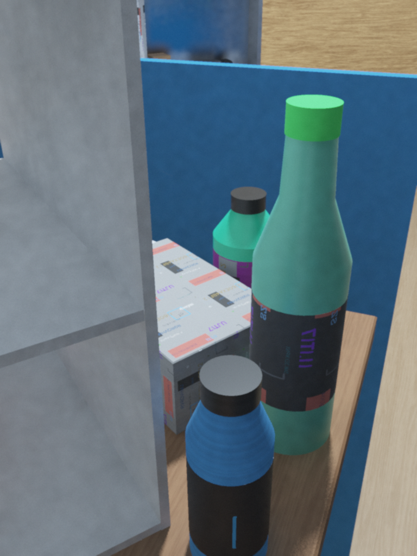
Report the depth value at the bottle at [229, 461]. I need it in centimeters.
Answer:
About 27.4 centimeters
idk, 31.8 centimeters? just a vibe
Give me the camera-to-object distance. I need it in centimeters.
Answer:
About 27.4 centimeters
